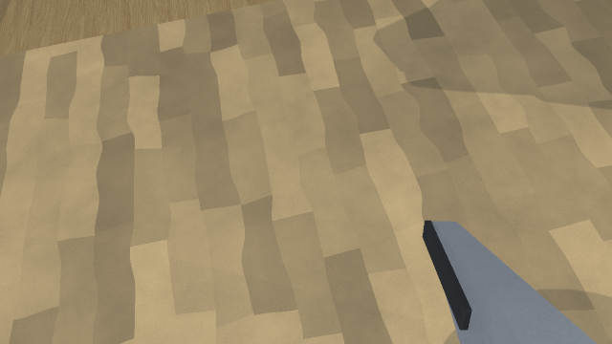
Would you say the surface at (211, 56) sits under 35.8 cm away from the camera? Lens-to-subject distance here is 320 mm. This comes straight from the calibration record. yes
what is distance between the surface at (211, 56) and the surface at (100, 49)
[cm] 8 cm
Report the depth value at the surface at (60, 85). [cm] 31.6 cm
